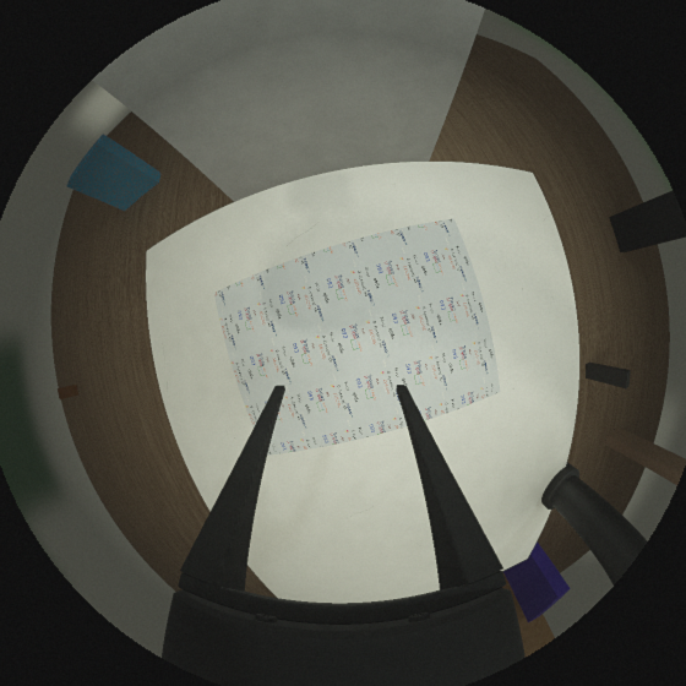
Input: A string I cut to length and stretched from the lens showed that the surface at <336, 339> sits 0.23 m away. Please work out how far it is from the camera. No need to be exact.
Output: 0.23 m.
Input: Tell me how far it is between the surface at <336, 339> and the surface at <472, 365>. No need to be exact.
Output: 0.15 m.
